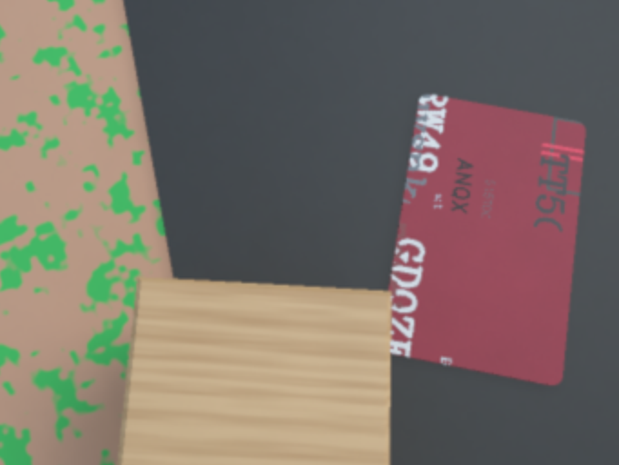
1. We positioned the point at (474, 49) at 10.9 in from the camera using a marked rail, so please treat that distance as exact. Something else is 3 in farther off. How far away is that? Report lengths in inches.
13.9
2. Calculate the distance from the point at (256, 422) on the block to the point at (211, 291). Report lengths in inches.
1.3
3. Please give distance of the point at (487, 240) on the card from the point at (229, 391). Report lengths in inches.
4.6
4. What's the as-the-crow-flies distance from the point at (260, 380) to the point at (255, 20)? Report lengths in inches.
6
